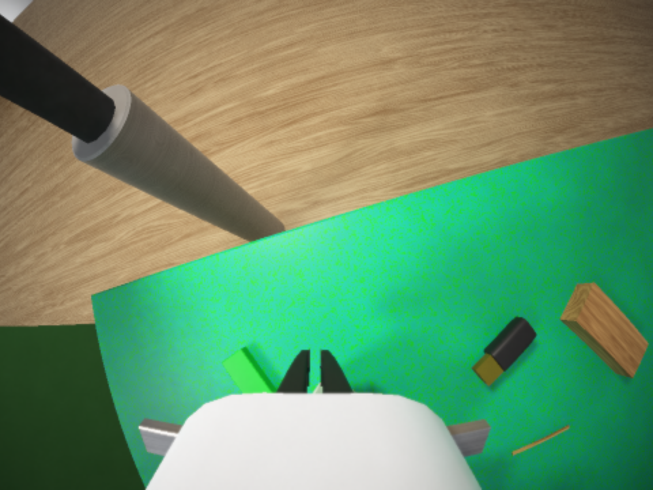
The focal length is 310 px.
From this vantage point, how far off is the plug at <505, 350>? 16.7 cm
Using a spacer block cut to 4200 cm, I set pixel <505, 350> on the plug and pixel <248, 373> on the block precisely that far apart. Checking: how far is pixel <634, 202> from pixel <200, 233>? 95.2 cm
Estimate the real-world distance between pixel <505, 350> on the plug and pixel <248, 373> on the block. 4200 cm can't be right. It looks like about 16.8 cm.
